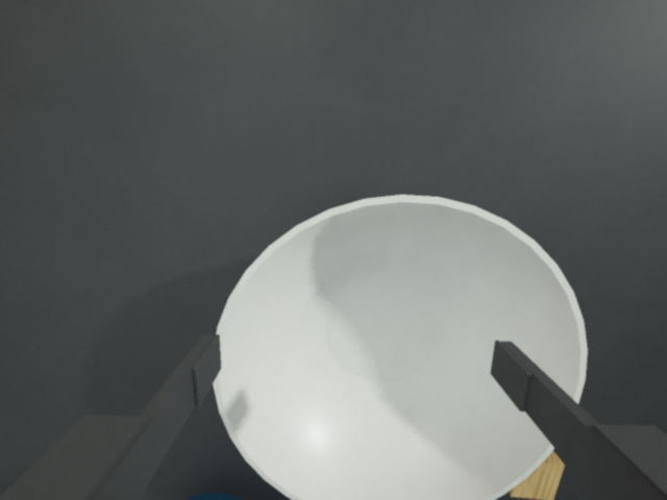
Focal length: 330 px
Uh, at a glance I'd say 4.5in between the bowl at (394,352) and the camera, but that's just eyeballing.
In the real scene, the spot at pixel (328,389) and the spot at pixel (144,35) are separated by 9.2in, point to point.
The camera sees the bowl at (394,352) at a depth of 8.6in.
